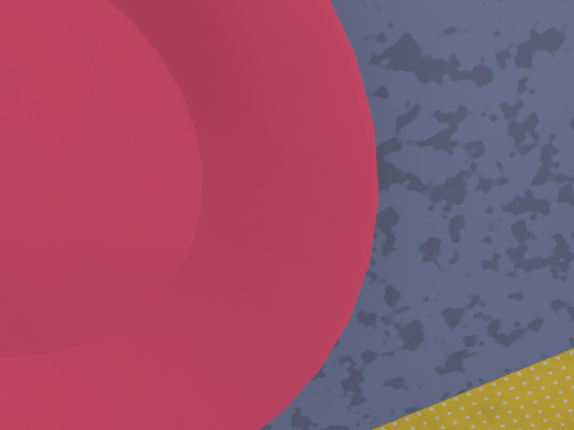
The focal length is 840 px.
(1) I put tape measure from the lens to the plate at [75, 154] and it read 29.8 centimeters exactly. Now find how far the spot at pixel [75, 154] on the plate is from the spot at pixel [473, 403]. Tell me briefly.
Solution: Straight line: 129.1 centimeters.
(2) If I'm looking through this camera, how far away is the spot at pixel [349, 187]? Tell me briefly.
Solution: The depth is 28 centimeters.
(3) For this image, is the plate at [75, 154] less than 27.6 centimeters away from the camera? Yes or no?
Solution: No
